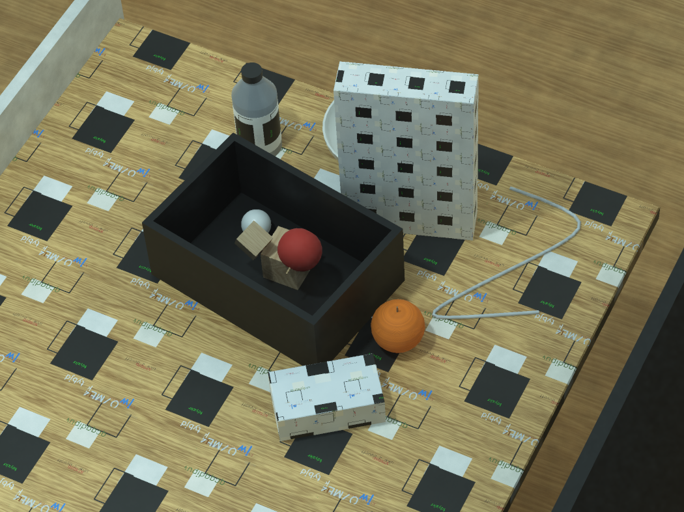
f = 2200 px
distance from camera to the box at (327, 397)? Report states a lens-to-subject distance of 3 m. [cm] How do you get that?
Distance from the camera = 300.0 cm (from the question)
There's nothing to calculate: the depth is 300.0 cm.
